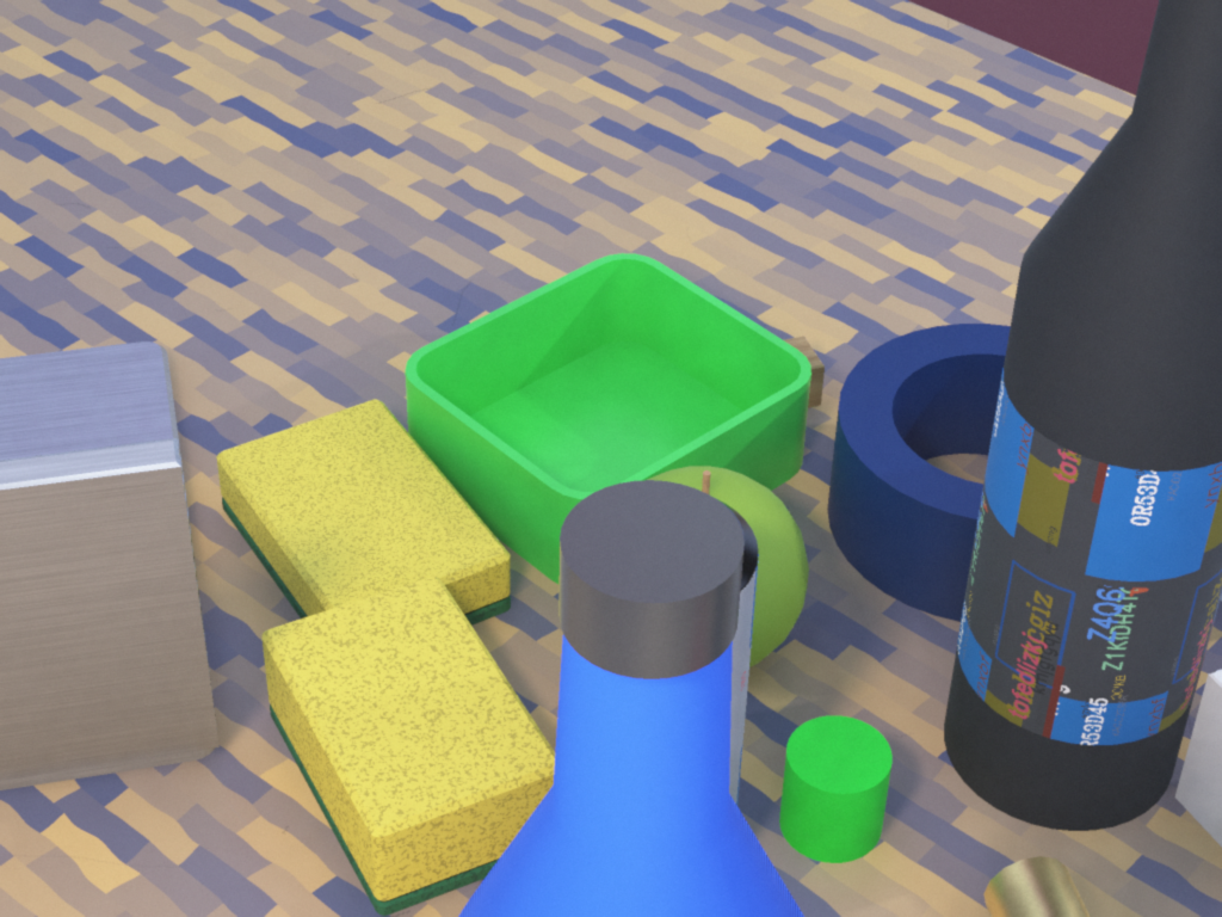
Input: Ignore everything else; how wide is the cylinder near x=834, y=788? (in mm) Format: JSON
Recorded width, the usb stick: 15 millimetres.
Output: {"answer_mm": 32}
